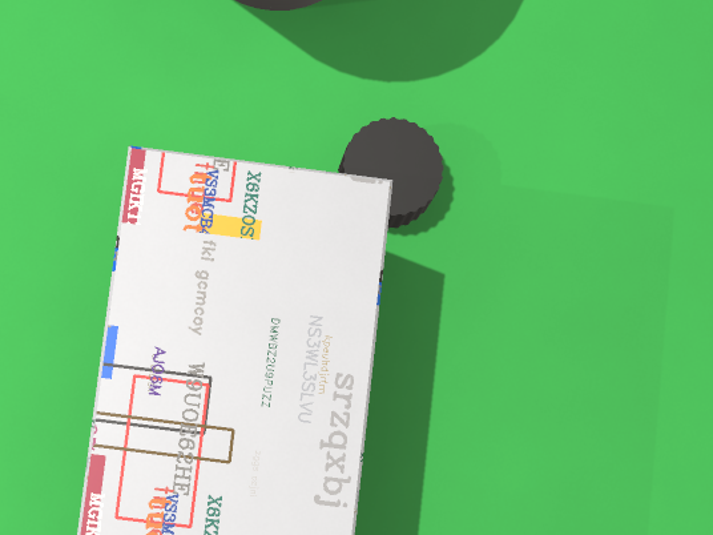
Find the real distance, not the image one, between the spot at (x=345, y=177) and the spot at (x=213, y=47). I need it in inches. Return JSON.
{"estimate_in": 3.7}
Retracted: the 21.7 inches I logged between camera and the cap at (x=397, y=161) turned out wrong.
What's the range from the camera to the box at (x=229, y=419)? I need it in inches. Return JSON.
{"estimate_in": 20.5}
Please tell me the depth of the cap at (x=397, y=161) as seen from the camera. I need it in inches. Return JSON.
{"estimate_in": 23.4}
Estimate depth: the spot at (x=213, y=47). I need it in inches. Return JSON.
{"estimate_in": 24.1}
